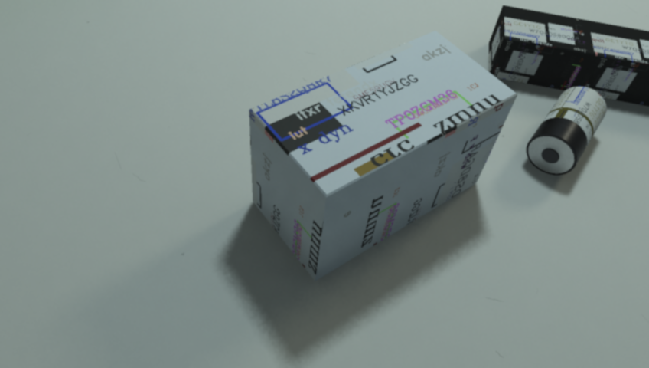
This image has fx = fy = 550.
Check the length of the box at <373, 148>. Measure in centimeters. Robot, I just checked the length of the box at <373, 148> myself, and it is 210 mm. 21cm
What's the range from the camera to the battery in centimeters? 48.6cm
